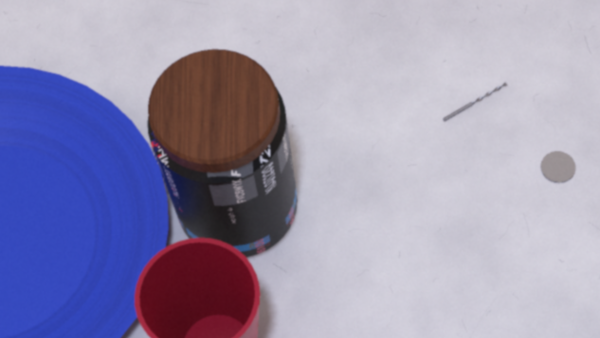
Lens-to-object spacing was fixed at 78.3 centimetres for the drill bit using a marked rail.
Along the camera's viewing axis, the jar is 63 centimetres out.
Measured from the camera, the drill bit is 78.3 centimetres away.
